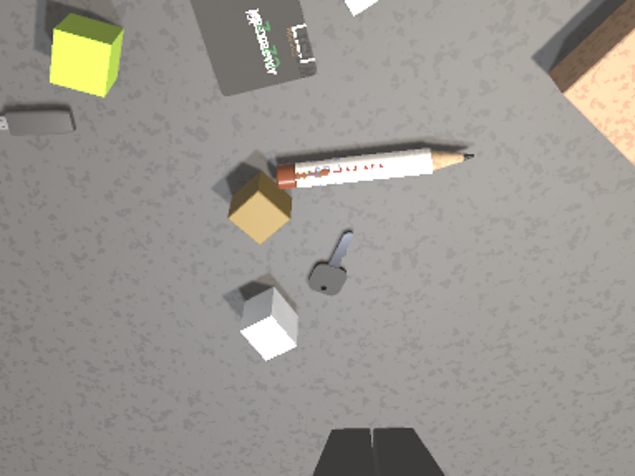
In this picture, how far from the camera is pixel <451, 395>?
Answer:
52.5cm
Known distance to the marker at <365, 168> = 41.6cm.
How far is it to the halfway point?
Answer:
20.8cm
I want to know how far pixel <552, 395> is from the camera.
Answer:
52.8cm
